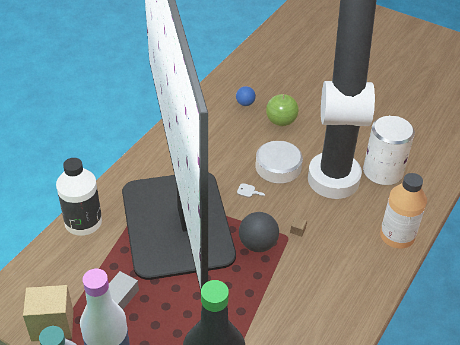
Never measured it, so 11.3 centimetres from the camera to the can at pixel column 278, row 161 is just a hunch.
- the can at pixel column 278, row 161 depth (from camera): 131.6 centimetres
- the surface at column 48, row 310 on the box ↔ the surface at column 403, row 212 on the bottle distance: 56.8 centimetres
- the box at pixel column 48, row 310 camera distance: 104.8 centimetres
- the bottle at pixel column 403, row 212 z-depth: 116.3 centimetres
